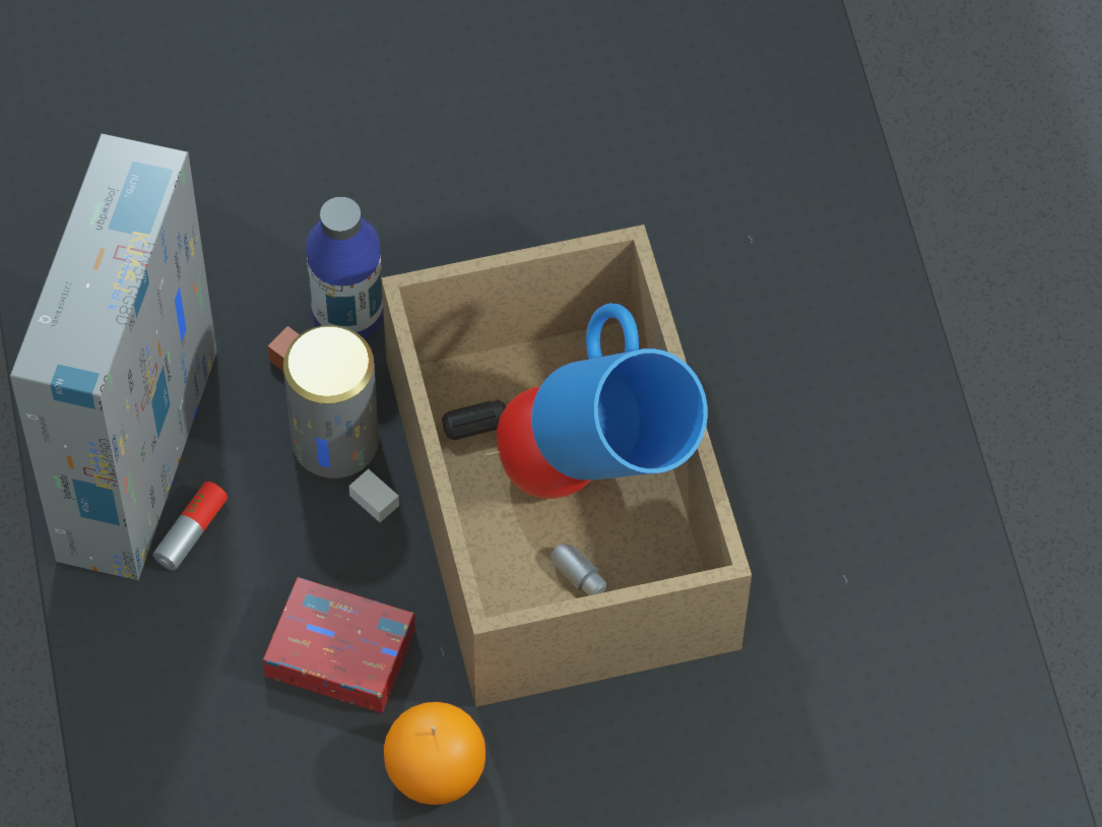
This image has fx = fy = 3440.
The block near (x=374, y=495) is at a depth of 2.57 metres.
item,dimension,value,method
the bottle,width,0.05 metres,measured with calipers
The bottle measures 0.05 metres across.
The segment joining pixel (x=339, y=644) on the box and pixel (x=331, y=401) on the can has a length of 0.16 metres.
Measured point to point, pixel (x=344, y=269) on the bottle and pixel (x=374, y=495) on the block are 0.16 metres apart.
